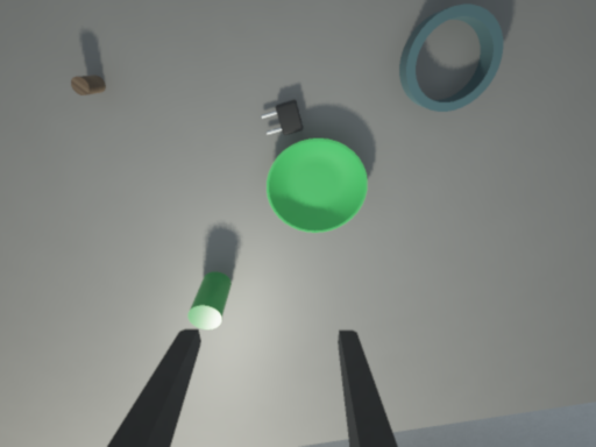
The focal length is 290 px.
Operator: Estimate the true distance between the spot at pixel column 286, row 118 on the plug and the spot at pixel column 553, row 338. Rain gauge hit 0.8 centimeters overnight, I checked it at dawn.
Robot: 61.2 centimeters
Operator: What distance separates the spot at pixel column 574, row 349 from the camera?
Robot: 54.7 centimeters
